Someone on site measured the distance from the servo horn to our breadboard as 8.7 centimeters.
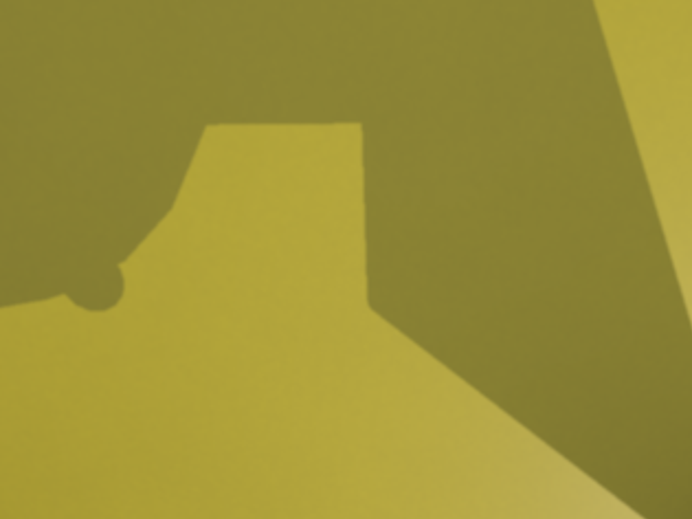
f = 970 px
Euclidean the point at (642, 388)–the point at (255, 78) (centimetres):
4.5
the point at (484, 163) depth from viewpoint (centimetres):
8.4
